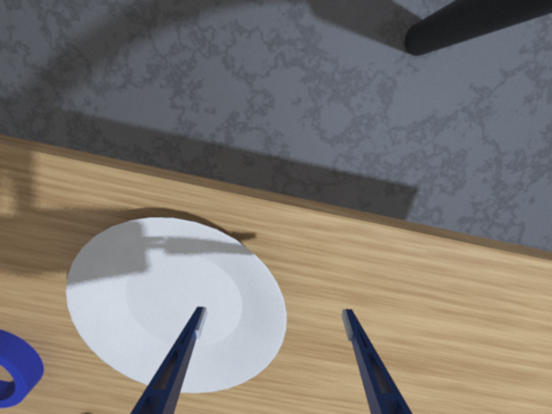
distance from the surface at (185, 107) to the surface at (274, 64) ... 0.326 m.
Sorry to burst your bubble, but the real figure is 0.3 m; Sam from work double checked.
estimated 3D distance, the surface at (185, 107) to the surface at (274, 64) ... 0.3 m.
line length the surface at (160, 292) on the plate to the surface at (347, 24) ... 0.822 m.
